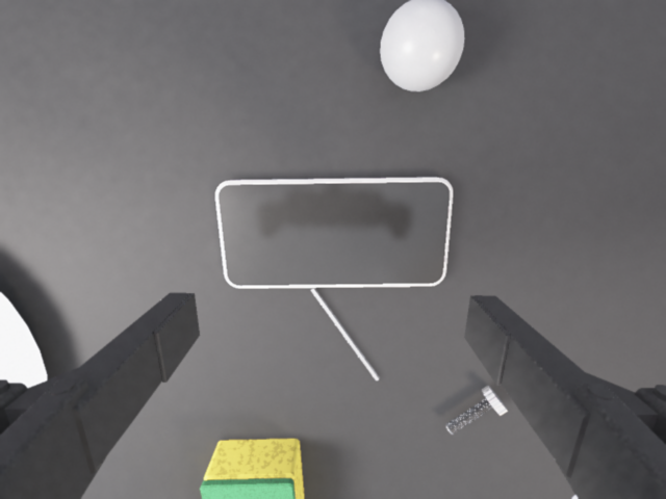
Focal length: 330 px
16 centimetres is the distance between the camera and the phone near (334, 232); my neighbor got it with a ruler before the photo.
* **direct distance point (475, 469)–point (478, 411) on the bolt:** 6 centimetres
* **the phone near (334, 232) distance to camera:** 16 centimetres
